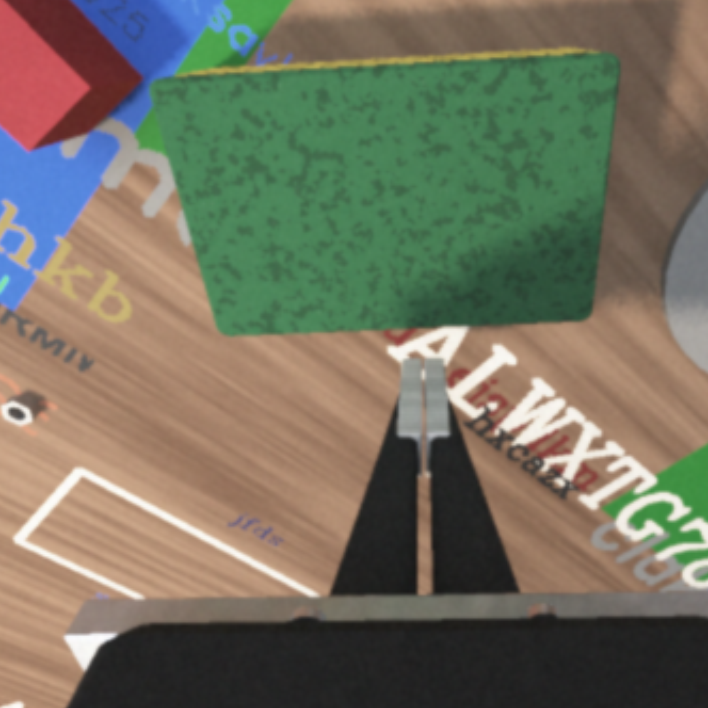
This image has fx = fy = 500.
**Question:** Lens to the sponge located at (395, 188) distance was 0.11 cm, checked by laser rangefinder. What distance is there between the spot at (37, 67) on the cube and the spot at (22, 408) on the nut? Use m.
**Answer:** about 0.128 m

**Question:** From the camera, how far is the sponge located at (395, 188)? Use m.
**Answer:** That 0.11 cm doesn't fit this picture. I'd estimate 0.108 m.

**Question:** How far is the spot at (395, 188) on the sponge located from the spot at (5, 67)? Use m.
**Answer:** about 0.089 m

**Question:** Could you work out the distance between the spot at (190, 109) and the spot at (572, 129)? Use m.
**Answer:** about 0.081 m

